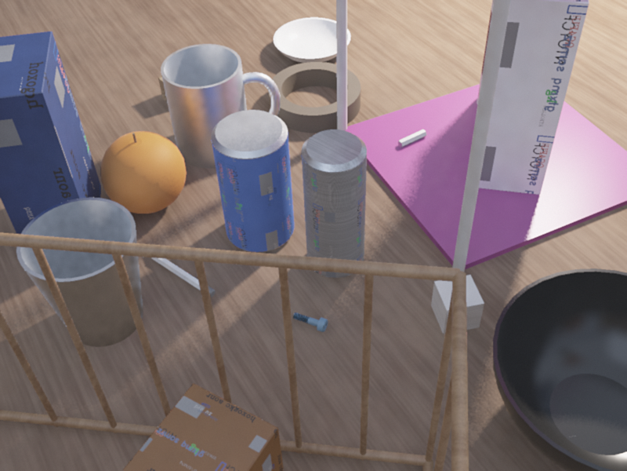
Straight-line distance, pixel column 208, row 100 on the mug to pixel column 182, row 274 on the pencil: 7 in.
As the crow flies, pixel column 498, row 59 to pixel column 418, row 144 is 11.3 in.
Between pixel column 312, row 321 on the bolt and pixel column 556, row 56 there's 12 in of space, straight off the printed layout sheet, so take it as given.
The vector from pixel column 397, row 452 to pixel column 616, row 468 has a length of 6.2 in.
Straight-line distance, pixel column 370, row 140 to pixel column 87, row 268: 13 in.
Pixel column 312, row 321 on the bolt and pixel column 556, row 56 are 12 in apart.
